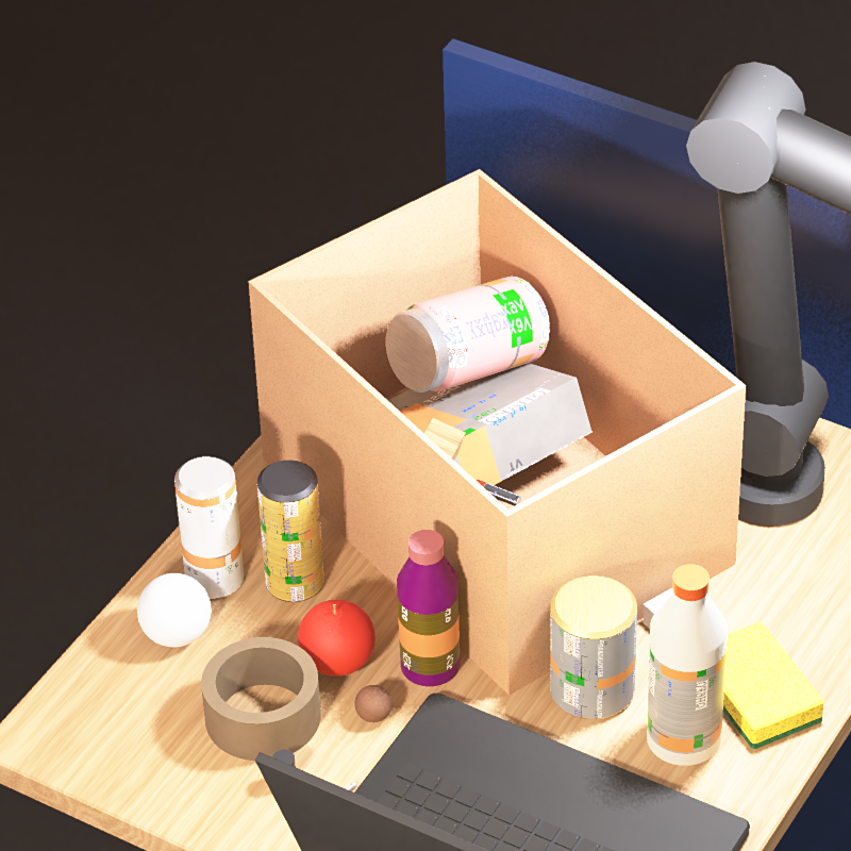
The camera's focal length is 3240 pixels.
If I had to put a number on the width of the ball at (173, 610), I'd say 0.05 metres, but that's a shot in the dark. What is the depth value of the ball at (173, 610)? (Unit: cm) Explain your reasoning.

Physical size ≈ 6.3 cm
Edges: (137, 610), (210, 610)
Size in the image = 210 − 137 = 73 px
Depth = focal length × physical size ÷ size in the image = 3240 × 6.3 ÷ 73 = 279.6 cm
